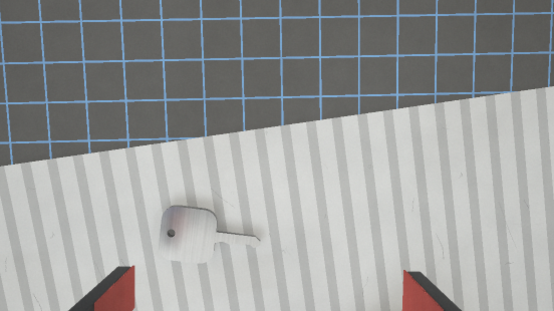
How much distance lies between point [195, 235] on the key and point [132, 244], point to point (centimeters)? Approximately 3.2cm
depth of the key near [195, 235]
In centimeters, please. Approximately 18.6cm
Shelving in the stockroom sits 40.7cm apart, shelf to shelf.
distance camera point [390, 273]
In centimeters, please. Approximately 19.7cm
